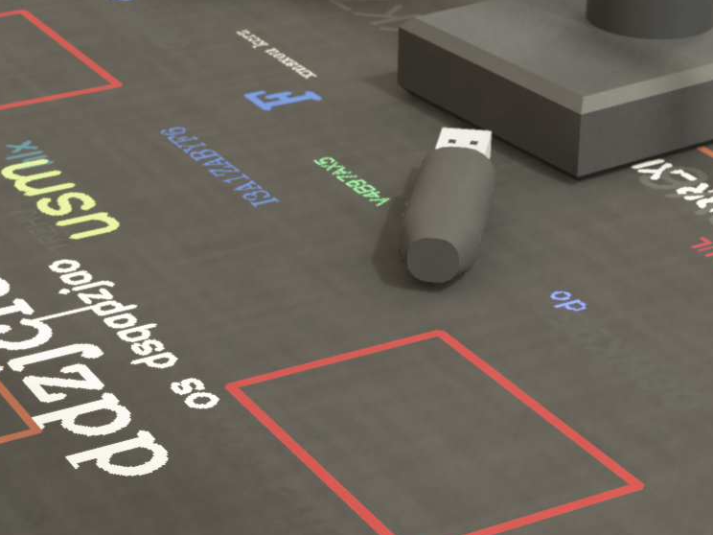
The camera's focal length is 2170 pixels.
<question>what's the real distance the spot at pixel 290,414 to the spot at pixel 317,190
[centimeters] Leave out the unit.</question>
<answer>7.4</answer>
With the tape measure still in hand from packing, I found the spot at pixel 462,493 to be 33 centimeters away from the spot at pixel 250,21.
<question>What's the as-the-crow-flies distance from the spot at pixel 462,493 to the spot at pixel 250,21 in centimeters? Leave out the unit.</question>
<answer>33</answer>
